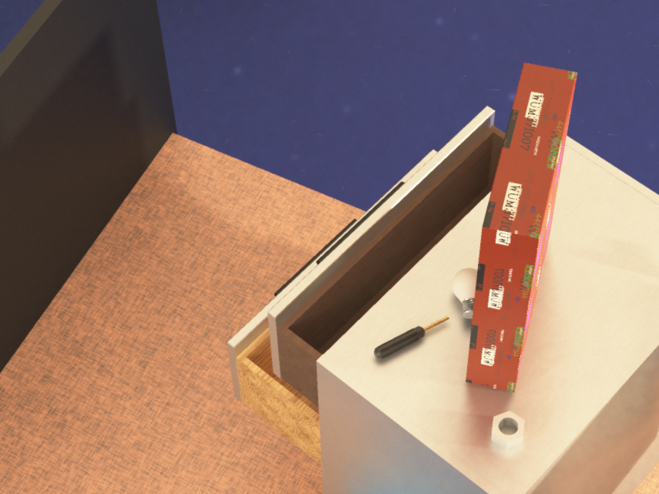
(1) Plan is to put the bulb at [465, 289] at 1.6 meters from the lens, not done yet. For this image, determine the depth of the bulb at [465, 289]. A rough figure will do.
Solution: 1.7 meters.
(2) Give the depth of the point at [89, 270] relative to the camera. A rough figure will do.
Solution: 2.3 meters.
